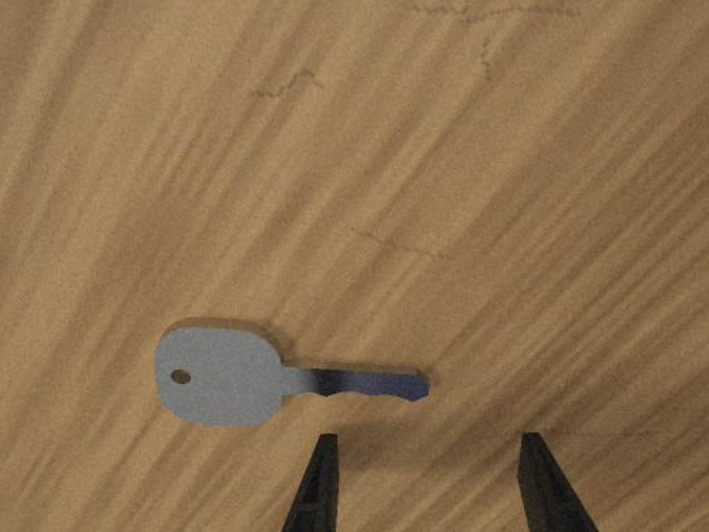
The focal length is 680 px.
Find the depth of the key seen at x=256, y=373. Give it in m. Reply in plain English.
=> Looks like 0.141 m.
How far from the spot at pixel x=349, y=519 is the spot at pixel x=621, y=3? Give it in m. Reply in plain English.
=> Estimated: 0.129 m.
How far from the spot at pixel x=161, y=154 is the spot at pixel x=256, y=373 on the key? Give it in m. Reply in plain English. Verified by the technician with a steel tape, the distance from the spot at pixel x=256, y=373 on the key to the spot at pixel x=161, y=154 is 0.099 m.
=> Using the given value, 0.099 m.
